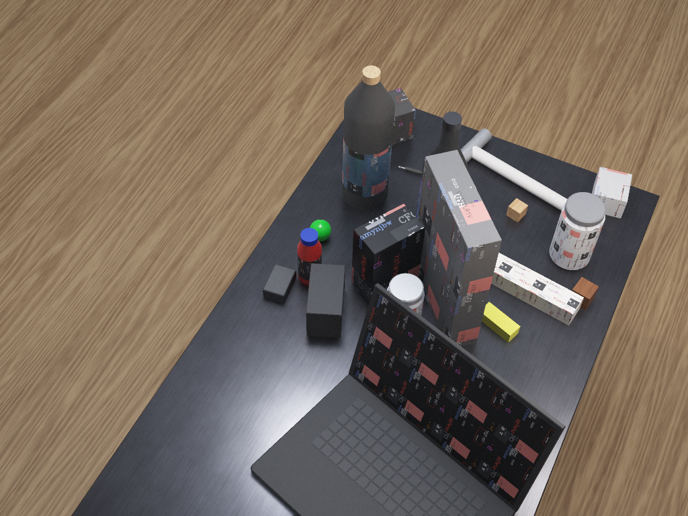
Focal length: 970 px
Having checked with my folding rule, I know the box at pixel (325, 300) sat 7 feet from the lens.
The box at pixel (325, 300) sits 7 feet from the camera.
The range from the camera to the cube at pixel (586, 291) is 7 feet.
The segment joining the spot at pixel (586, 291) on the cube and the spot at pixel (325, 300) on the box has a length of 2 feet.
